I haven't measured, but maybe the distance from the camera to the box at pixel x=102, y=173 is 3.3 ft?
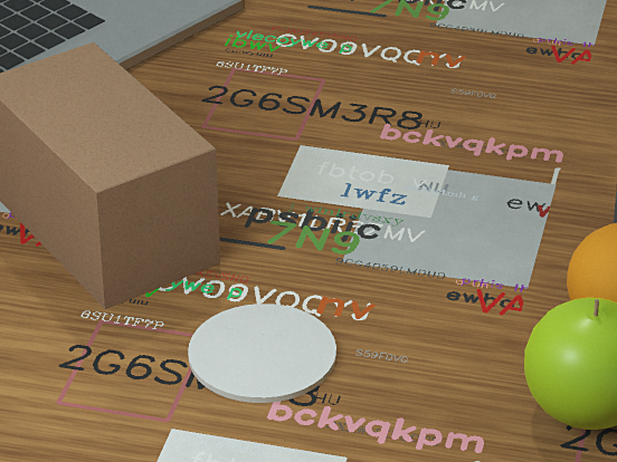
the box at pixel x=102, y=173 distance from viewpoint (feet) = 4.3
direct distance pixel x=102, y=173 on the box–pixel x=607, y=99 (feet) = 1.3
